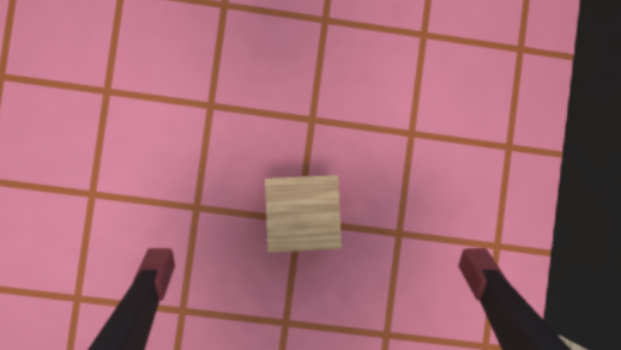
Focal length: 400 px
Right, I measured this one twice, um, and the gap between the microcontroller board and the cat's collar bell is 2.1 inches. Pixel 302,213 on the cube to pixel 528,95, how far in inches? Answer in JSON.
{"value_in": 6.2}
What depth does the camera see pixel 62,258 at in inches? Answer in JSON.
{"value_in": 8.5}
